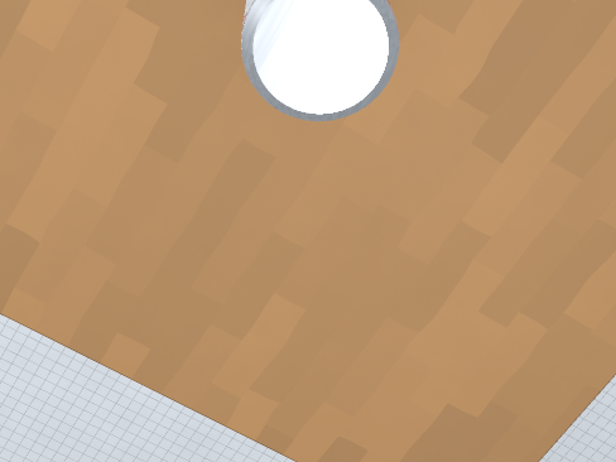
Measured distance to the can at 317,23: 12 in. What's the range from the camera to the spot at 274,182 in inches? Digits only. 18
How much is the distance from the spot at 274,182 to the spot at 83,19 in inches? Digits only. 4.2
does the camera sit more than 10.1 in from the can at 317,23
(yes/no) yes
